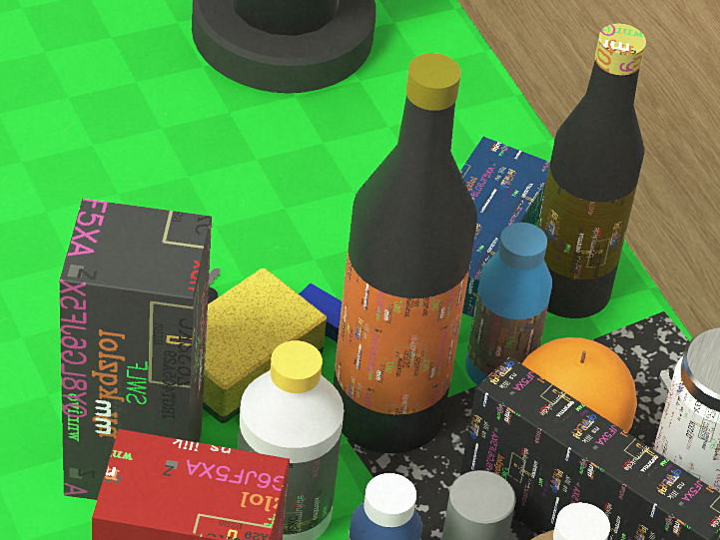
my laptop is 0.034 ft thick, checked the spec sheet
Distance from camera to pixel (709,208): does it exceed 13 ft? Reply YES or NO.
NO
